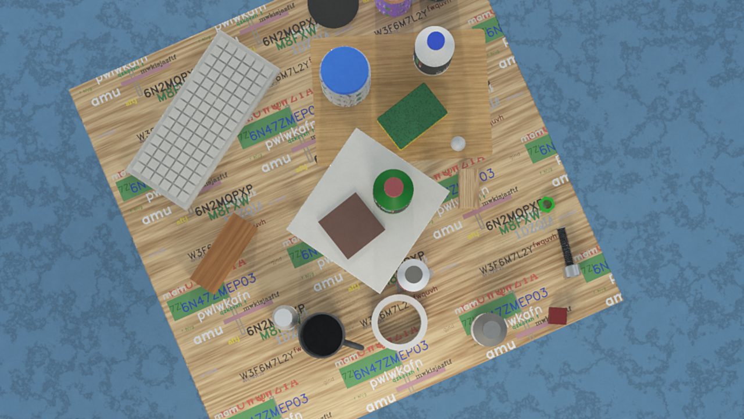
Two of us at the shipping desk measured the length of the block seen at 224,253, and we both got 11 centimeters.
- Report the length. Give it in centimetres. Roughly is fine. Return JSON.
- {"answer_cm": 11}
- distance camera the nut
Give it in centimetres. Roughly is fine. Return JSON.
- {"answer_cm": 218}
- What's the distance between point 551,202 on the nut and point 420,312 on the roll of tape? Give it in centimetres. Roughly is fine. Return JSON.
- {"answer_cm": 24}
